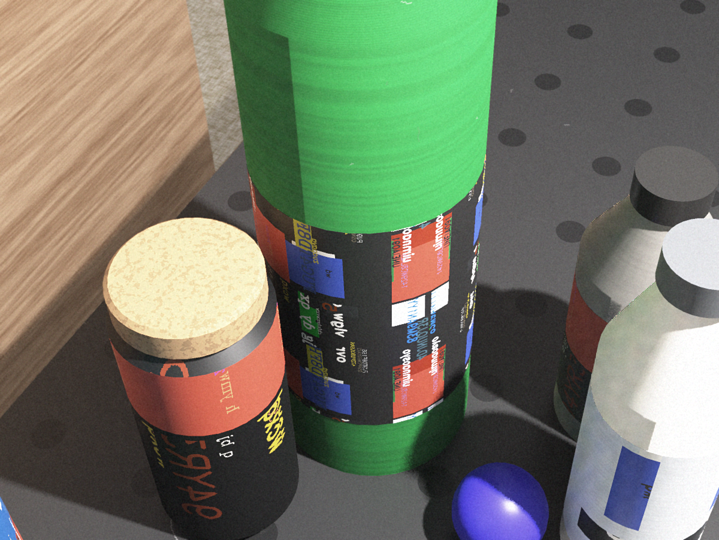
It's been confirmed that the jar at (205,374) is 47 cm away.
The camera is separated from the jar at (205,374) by 47 cm.
